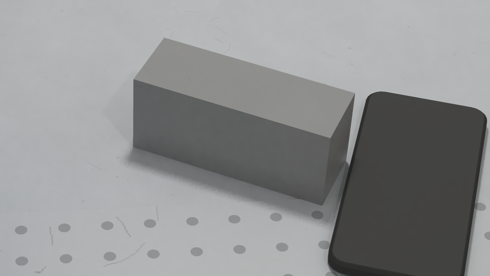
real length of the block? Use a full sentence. The true length of the block, not its pixel size, is 12 cm.
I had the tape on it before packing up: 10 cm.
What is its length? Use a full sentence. The longest visible dimension of the block is 10 cm.
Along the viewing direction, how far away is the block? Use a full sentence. The range from the camera to the block is 65 cm.
